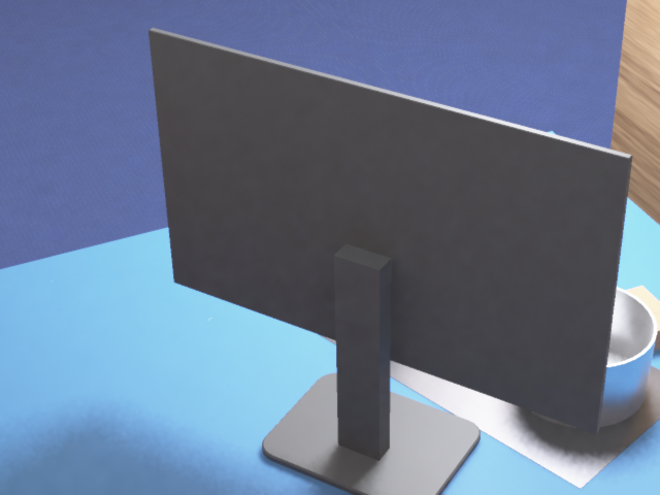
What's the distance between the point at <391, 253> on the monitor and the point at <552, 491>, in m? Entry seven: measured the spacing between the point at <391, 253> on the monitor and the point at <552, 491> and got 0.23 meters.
0.23 meters.
